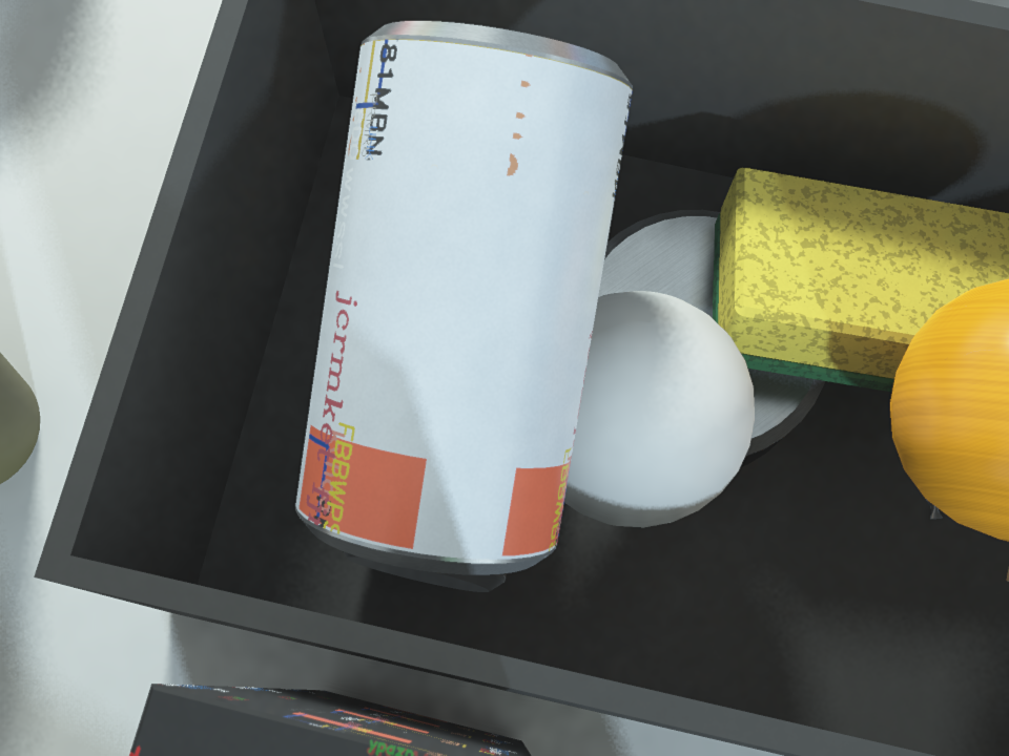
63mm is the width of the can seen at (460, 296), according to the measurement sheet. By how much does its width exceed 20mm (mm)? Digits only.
43
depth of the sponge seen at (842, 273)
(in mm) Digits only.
343
